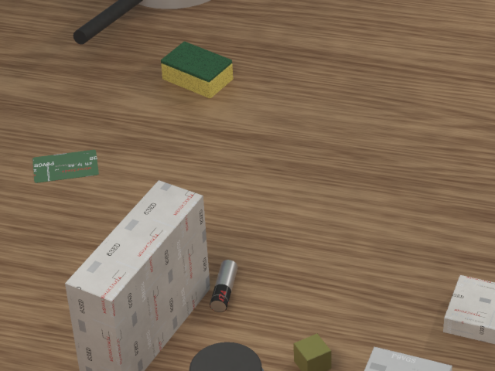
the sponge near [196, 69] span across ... 6 centimetres
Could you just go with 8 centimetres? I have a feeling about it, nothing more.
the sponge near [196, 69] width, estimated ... 6 centimetres
